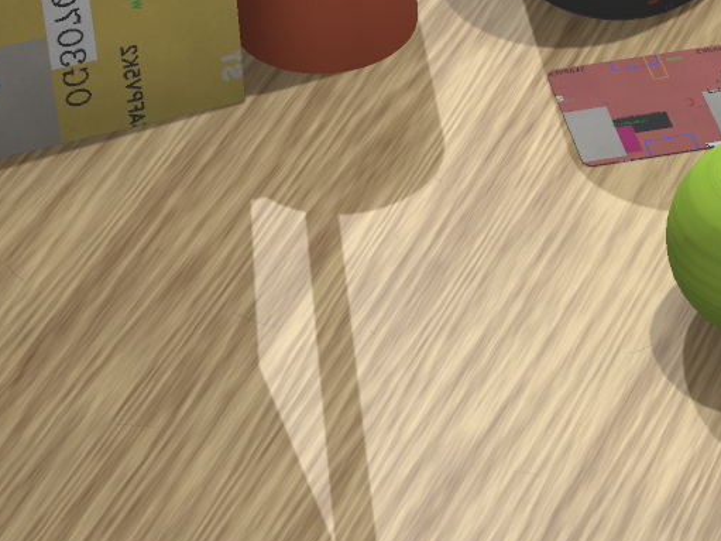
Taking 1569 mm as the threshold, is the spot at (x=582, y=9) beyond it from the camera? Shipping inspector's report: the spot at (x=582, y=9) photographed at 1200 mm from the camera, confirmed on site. no
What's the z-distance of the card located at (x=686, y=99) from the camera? roughly 1158 mm
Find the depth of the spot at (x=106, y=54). roughly 1132 mm
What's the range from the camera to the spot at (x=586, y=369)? roughly 1034 mm
